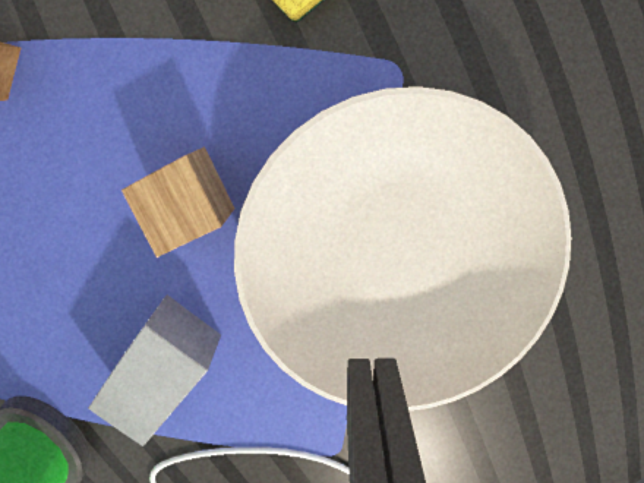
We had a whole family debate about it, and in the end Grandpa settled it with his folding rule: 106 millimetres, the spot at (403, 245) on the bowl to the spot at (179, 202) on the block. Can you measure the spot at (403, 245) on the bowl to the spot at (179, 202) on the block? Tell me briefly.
I get 106 millimetres.
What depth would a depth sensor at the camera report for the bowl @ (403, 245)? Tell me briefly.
The camera is 225 millimetres from the bowl @ (403, 245).
